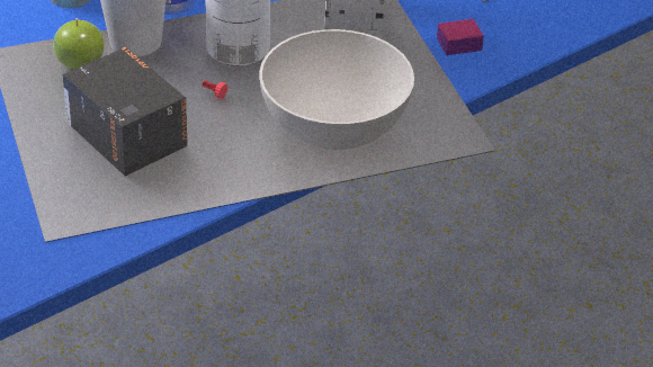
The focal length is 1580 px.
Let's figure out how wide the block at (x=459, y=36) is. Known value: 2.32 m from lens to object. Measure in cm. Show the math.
Depth = 232.0 cm, as given
Edges: (438, 39), (482, 34)
Apparent span = √((482 − 438)² + (39 − 34)²) = 44 px
Physical span = depth × apparent span / focal length = 232.0 × 44 / 1580 = 6.5 cm
